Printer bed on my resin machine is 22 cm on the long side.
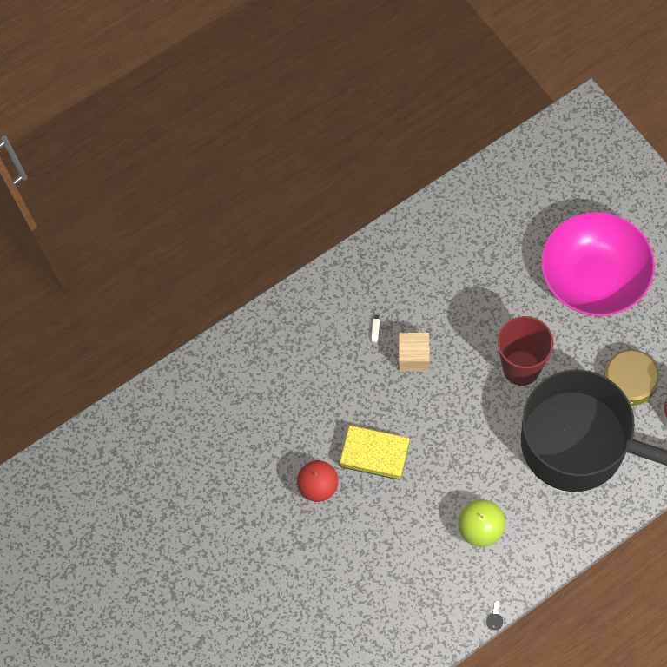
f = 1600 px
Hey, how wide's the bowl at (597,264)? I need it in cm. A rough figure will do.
18

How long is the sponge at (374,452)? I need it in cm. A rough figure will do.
10

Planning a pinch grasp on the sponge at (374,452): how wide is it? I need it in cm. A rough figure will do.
7

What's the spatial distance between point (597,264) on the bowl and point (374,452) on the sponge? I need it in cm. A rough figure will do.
49

